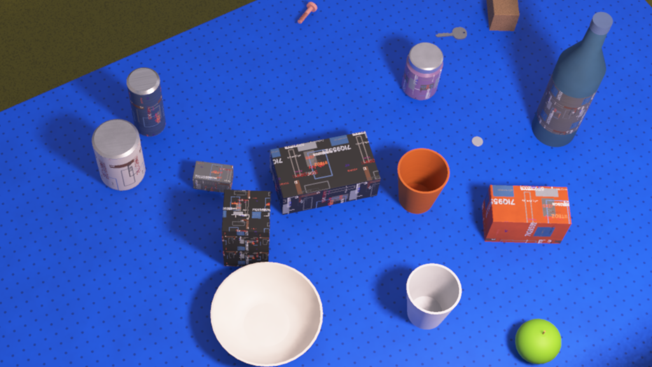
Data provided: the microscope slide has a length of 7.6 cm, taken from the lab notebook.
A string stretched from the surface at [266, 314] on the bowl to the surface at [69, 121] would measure 49 cm.
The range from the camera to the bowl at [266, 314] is 165 cm.
